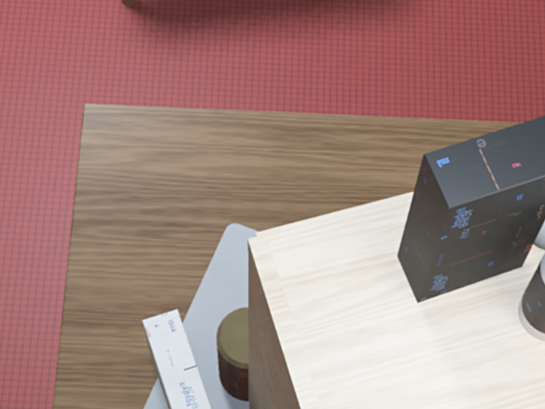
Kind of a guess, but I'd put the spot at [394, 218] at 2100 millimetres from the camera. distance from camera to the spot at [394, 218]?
1009 millimetres
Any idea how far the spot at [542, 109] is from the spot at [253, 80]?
590 millimetres
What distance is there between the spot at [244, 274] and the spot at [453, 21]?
1401 millimetres
